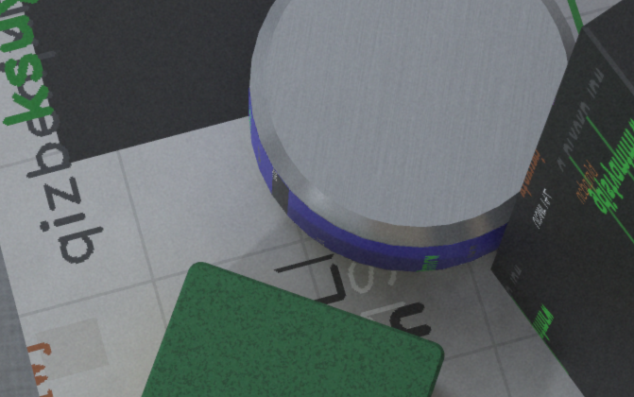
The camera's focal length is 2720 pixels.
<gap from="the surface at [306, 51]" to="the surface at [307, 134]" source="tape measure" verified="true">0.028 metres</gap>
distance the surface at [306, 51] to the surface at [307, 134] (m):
0.028
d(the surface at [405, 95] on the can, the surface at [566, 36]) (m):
0.057
